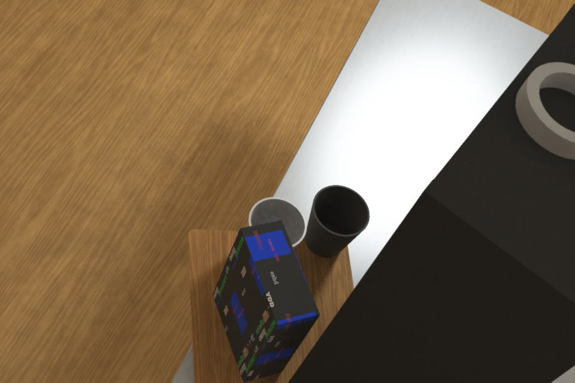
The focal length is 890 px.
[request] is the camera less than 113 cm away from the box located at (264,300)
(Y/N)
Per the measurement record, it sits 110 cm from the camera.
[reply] Y
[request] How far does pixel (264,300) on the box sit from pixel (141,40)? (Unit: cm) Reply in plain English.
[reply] The Euclidean distance from pixel (264,300) on the box to pixel (141,40) measures 146.6 cm.
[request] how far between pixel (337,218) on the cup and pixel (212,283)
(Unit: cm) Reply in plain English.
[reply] Going straight from pixel (337,218) on the cup to pixel (212,283) covers 22.6 cm.
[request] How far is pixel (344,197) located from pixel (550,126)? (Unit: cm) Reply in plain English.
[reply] Measured in 3D, the distance from pixel (344,197) to pixel (550,126) is 56.6 cm.
